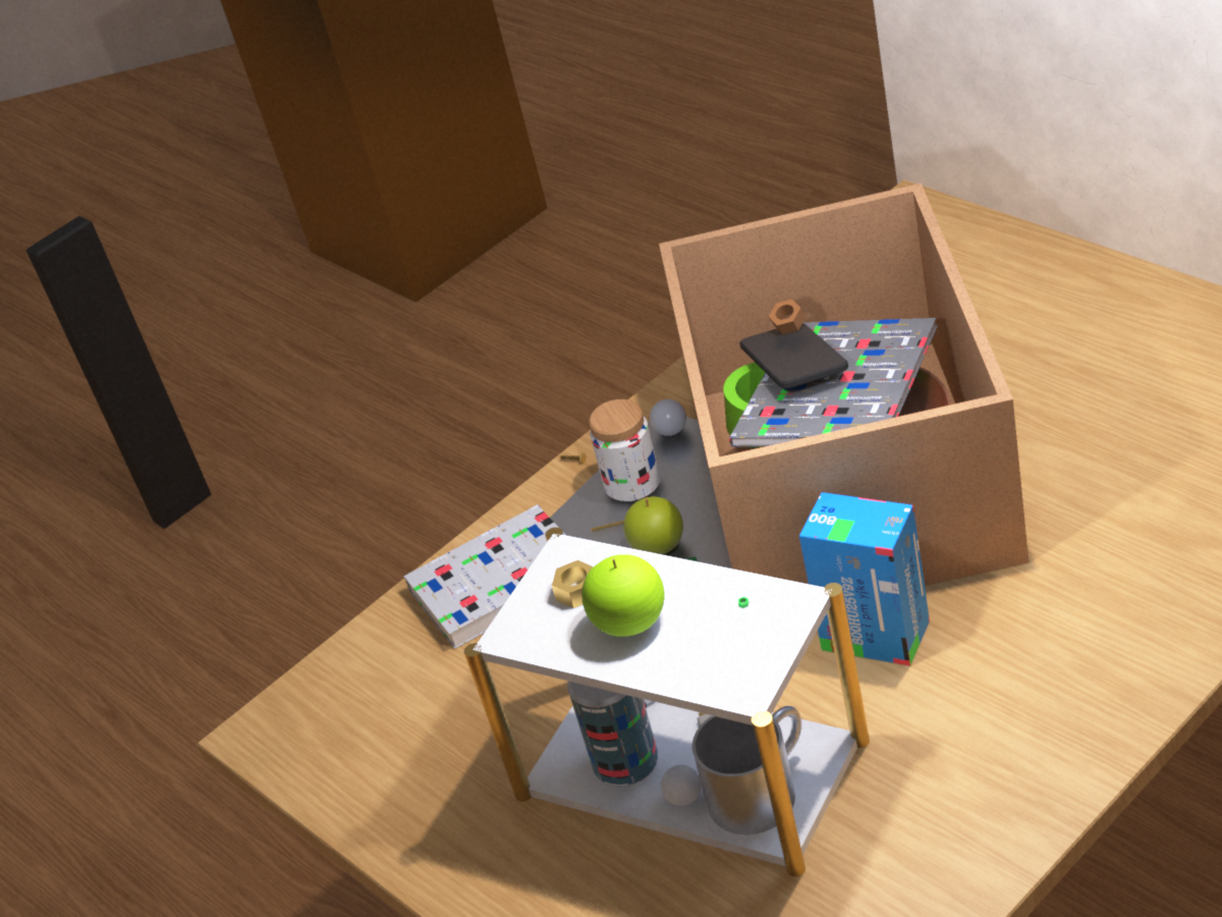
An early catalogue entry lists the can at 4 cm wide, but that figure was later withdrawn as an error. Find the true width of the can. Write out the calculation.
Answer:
Distance ≈ 192.1 cm
Endpoints: (582, 738), (648, 717)
Span in the image = √((648 - 582)² + (738 - 717)²) = 69 px
Focal length ≈ 2030 px
Actual span = distance · span in the image / focal length = 192.1 · 69 / 2030 = 6.5 cm
